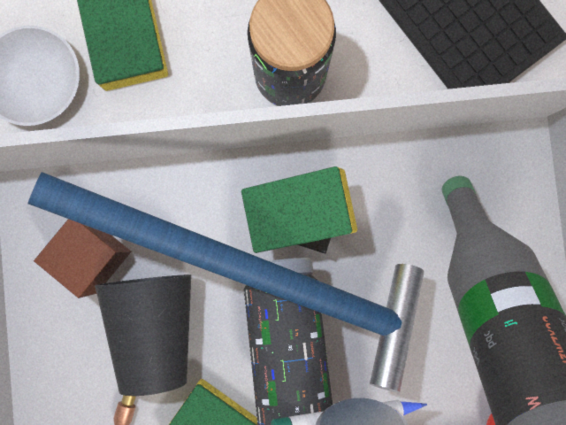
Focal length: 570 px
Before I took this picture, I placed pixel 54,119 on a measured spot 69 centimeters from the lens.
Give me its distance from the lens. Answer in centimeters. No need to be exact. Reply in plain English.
69 centimeters.

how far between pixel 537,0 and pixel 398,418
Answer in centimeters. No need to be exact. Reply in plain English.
I get 51 centimeters.

